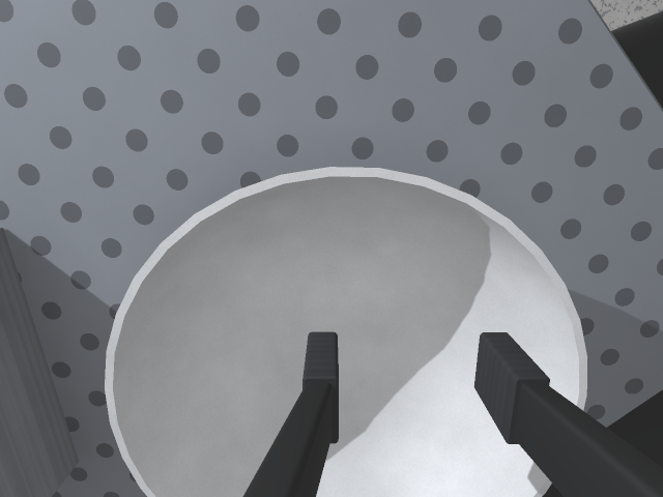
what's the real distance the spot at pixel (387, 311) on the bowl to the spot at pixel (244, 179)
9 cm.
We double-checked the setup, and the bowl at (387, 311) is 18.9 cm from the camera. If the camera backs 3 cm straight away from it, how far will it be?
21.9 cm.
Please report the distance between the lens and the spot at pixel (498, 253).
15 cm.
